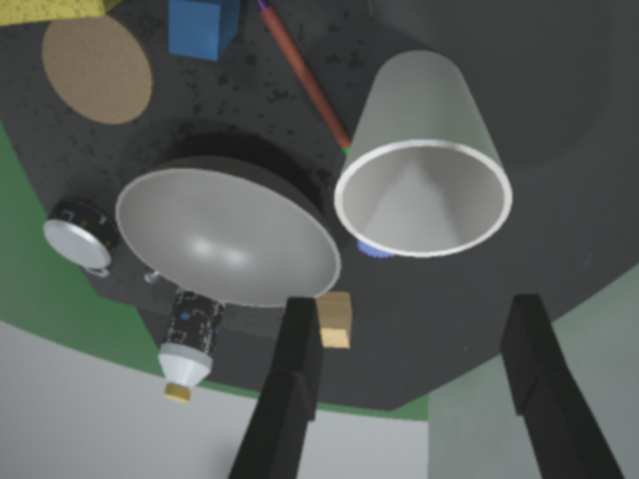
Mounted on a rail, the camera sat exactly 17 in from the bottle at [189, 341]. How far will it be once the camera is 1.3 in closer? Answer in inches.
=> 15.7 in
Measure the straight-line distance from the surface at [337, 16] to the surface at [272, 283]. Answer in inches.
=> 9.9 in
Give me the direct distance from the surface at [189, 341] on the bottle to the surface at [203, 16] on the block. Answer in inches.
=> 13.9 in
